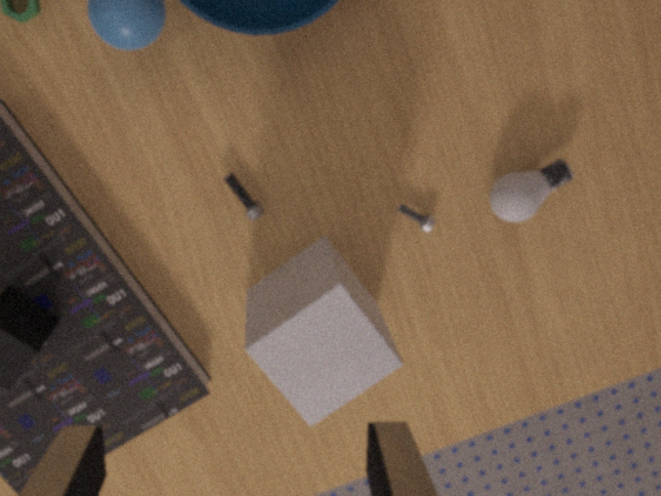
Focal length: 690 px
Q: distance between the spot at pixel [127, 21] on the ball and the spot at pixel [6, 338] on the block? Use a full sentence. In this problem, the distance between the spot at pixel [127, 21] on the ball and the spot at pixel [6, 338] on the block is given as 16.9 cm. Going straight from the spot at pixel [127, 21] on the ball to the spot at pixel [6, 338] on the block covers 16.9 cm.
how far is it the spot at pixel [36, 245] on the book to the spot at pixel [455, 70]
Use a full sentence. Taking depth into account, the spot at pixel [36, 245] on the book and the spot at pixel [455, 70] are 25.1 cm apart.
